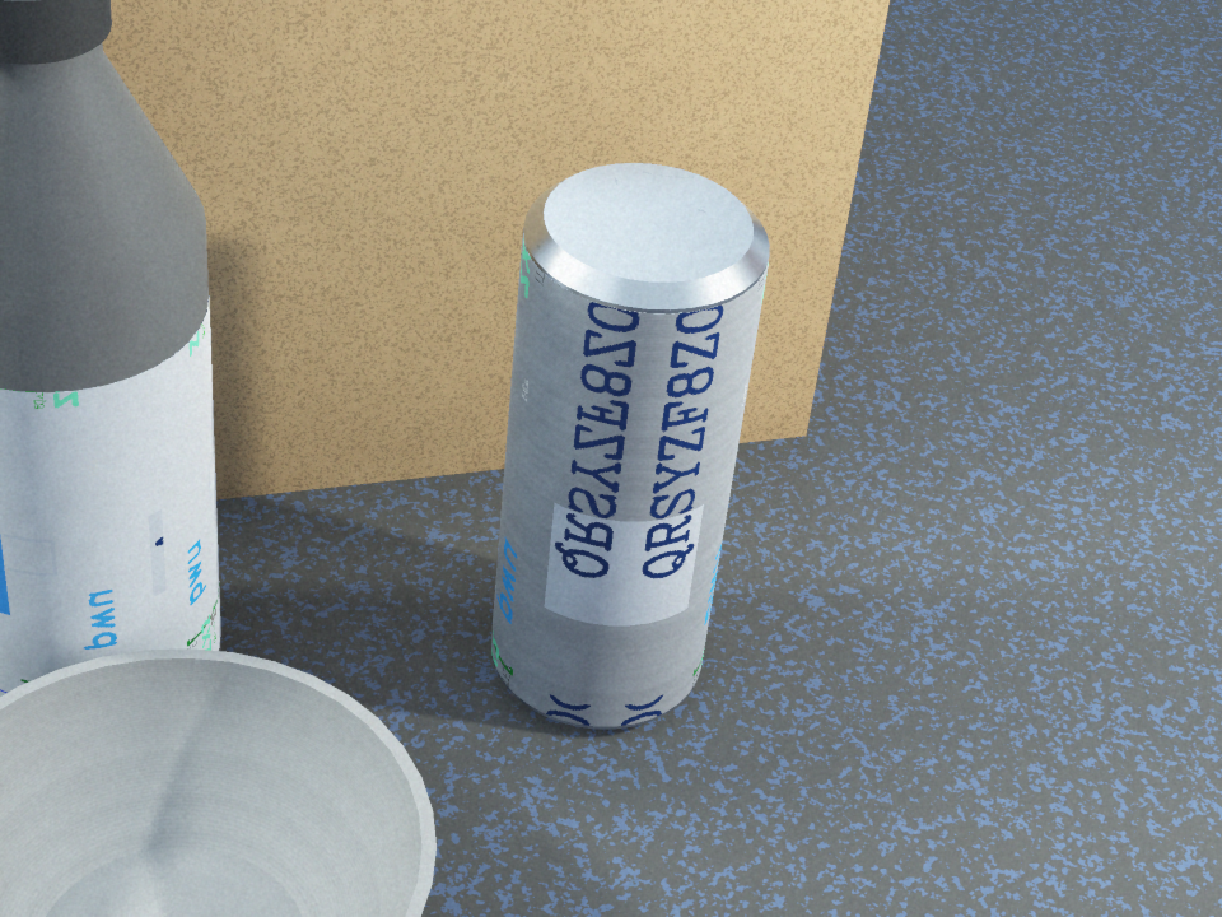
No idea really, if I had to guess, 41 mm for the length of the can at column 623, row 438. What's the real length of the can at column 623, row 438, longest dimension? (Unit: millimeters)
138 mm.
